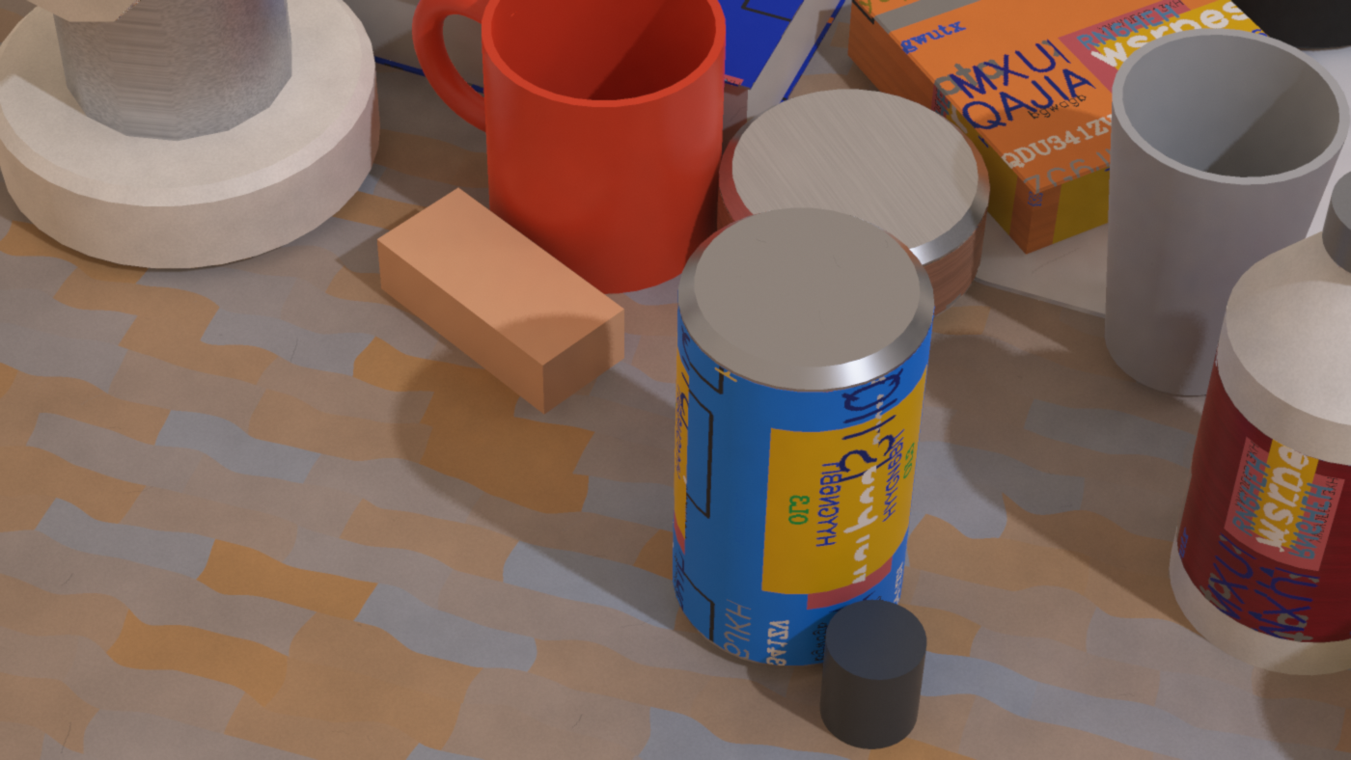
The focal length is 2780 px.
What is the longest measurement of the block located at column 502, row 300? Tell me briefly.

Probably 0.08 m.

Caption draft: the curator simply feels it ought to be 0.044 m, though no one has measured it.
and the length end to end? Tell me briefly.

close to 0.08 m

